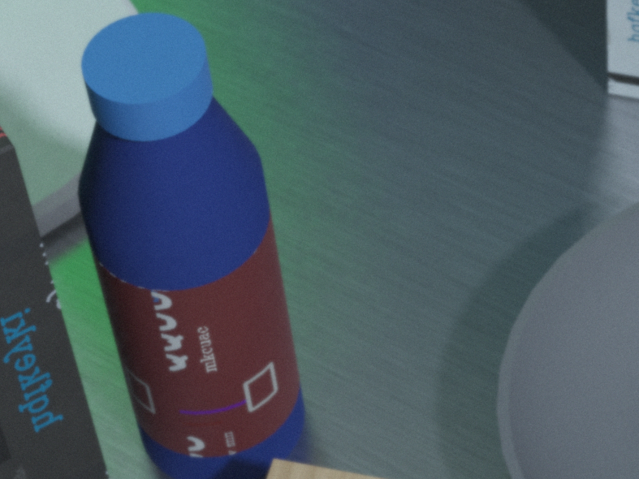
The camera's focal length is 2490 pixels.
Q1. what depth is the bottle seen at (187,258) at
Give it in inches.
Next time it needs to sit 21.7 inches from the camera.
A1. About 24.1 inches from the camera.

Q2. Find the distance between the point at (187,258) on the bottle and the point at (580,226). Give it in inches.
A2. I'd say 6.5 inches.

